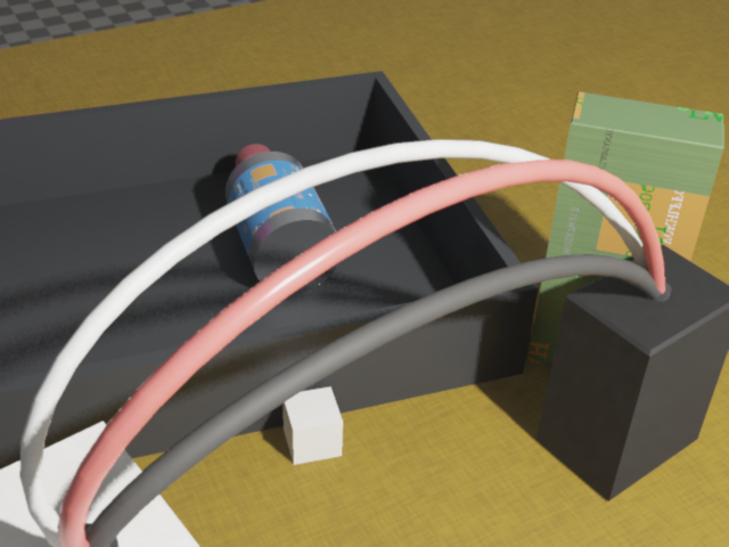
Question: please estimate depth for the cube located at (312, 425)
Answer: It's roughly 61.5cm from the lens.

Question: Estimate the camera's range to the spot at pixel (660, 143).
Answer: Roughly 58.5cm from the viewpoint.

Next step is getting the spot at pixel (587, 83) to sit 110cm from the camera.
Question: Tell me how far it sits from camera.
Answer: Looks like 102.6cm.

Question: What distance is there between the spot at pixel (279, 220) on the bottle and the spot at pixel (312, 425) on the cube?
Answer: About 16.5cm, straight-line.

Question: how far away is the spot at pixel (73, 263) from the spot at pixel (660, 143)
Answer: Somewhere around 43.1cm.

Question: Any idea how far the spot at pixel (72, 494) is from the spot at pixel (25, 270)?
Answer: Just about 47.2cm.

